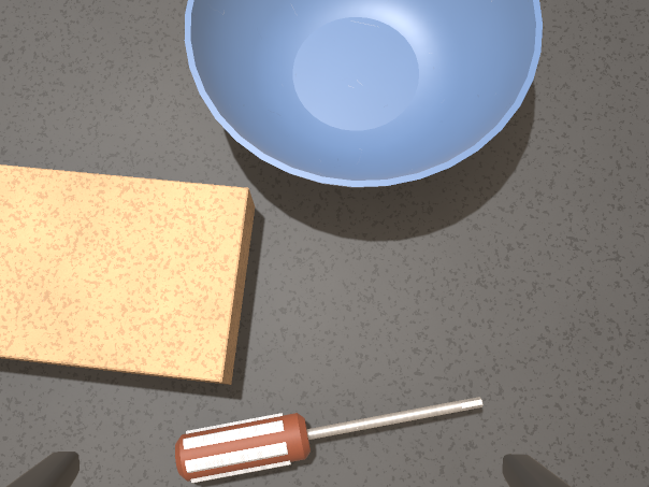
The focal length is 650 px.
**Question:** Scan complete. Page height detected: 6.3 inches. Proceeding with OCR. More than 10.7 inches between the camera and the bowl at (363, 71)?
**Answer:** yes

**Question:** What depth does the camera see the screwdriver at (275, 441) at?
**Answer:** Looks like 11.5 inches.

